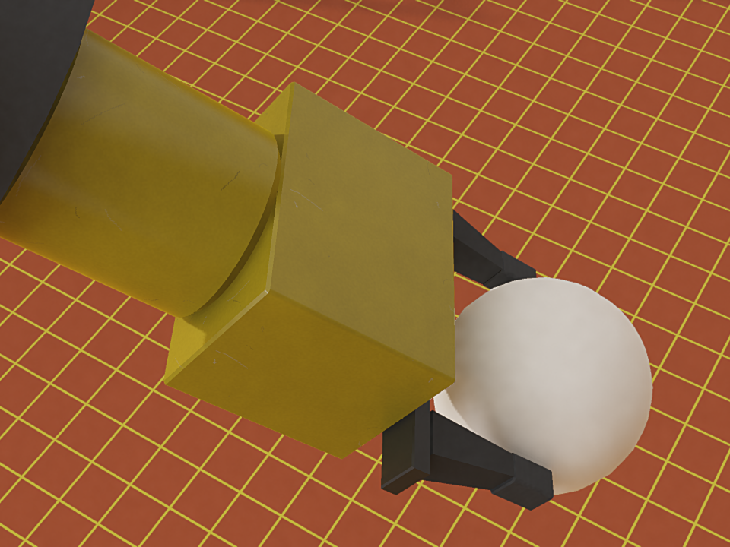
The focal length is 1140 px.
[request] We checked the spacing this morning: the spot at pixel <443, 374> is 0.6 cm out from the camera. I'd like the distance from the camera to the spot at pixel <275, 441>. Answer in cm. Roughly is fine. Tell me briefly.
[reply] Looks like 58 cm.
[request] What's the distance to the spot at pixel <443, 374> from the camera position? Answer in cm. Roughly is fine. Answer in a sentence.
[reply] That 0.6 cm doesn't fit this picture. I'd estimate 29 cm.
